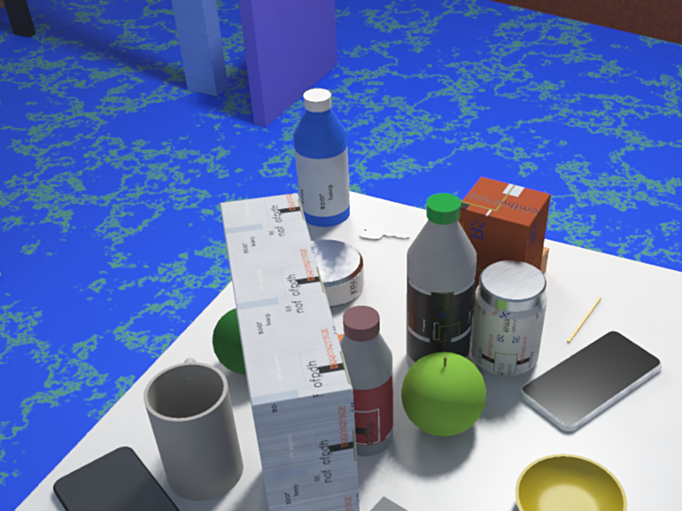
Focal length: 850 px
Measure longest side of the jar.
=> About 4 in.
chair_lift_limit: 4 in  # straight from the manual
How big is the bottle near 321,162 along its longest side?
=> About 6 in.
